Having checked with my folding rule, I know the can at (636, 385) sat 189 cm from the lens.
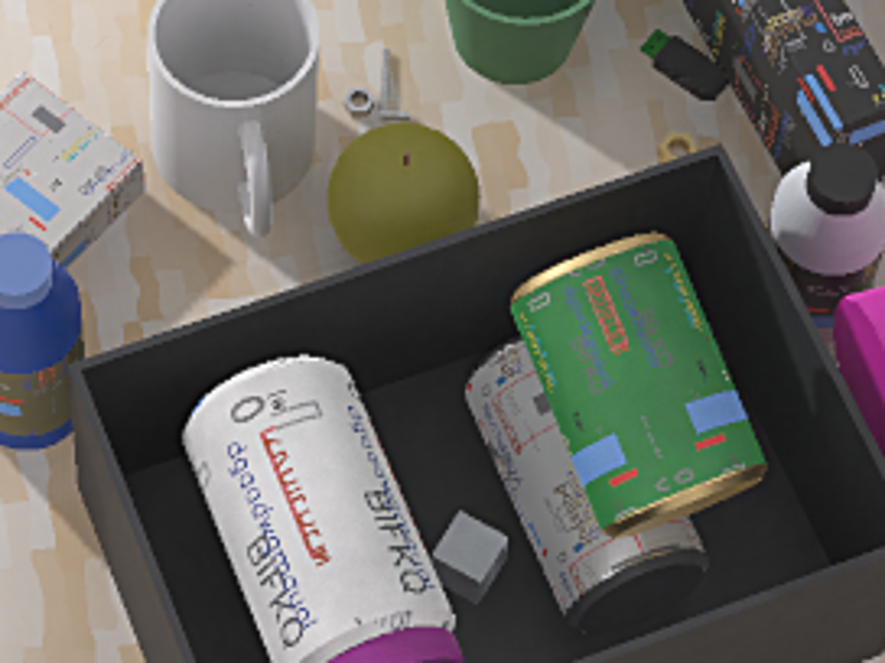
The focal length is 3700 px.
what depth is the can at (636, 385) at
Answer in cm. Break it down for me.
Distance from the camera = 189.0 cm (given)
No estimate is needed, so the answer is 189.0 cm.
